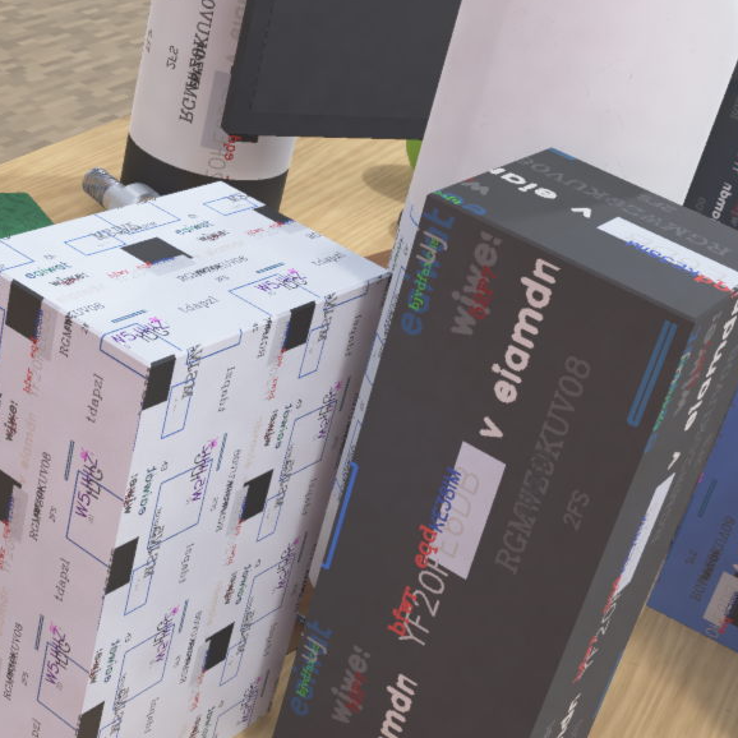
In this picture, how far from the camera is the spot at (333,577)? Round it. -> around 45 cm
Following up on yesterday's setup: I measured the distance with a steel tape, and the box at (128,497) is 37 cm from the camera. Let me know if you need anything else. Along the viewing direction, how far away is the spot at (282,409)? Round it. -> around 41 cm
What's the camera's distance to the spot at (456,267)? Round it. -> around 40 cm
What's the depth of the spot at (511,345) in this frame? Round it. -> around 40 cm
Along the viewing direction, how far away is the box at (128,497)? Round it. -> 37 cm
